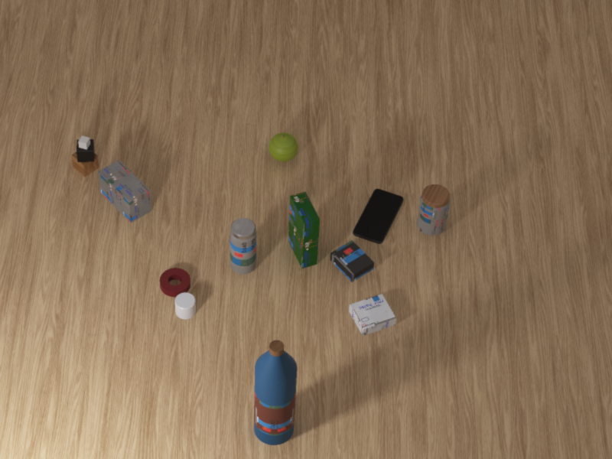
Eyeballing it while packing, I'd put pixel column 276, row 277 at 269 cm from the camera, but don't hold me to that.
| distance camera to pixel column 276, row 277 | 368 cm |
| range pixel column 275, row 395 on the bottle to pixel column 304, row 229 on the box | 49 cm |
